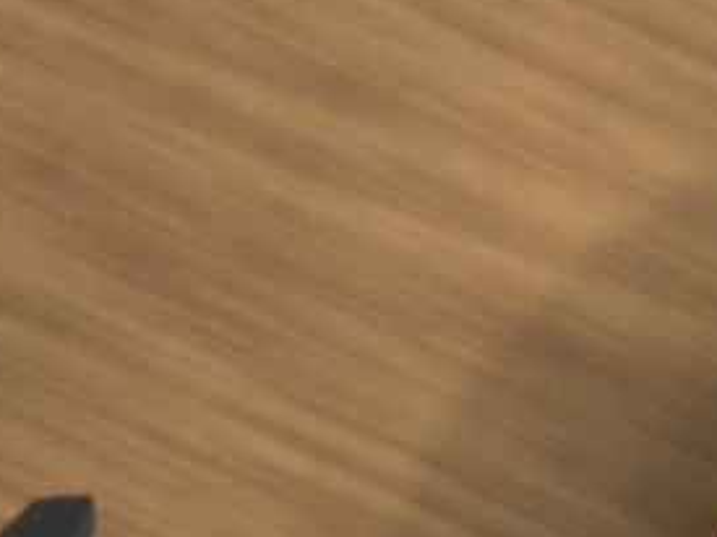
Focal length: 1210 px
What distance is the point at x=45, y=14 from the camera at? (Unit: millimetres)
201
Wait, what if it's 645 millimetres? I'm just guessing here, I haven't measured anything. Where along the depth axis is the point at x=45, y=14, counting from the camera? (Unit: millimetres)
201
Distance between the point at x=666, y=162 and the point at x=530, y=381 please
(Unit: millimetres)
43
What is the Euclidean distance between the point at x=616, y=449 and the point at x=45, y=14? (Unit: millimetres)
119
